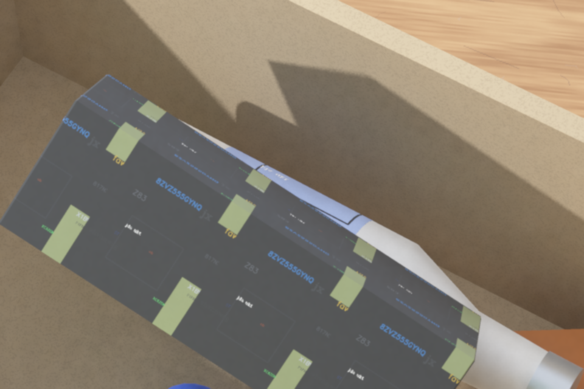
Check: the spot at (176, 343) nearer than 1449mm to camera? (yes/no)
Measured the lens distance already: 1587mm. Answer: No
